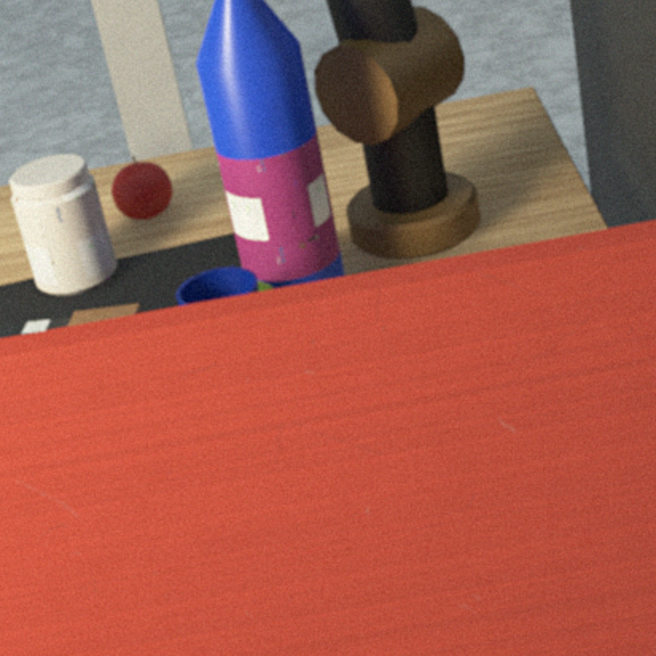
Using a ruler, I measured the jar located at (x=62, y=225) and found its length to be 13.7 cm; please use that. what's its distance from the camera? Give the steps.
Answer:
Real size: about 13.7 cm (as stated)
Edges: (43, 157), (83, 292)
Size in pixels = sqrt((83 - 43)^2 + (292 - 157)^2) = 141 px
Focal length: about 1460 px
Depth = focal length * real size / size in pixels = 1460 * 13.7 / 141 = 141.9 cm
